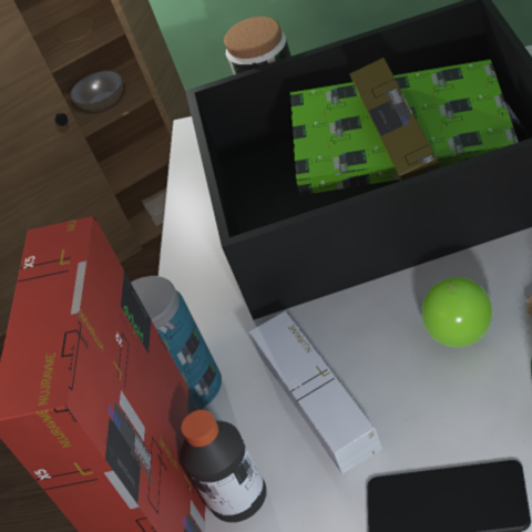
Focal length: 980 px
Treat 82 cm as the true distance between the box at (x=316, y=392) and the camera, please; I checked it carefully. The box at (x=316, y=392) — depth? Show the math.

Depth ≈ 82.0 cm, as given
Answer: 82.0 cm
